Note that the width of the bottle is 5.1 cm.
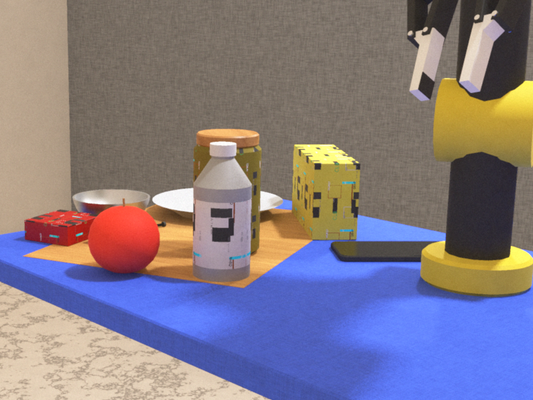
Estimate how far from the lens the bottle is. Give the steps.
Real size ≈ 5.1 cm (as stated)
Endpoints: (193, 211), (250, 211)
Size in the image = 250 - 193 = 57 px
Focal length ≈ 900 px
Distance = focal length * real size / size in the image = 900 * 5.1 / 57 = 80.5 cm
